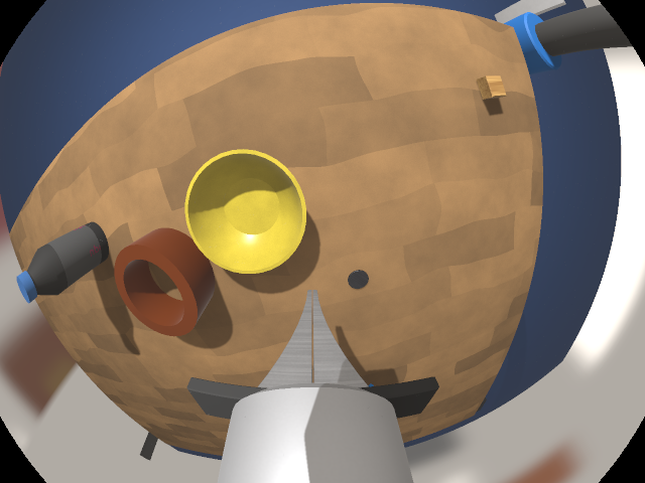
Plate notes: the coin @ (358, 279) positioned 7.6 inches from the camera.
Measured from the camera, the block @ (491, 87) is 4.8 inches away.
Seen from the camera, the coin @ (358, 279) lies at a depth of 7.6 inches.
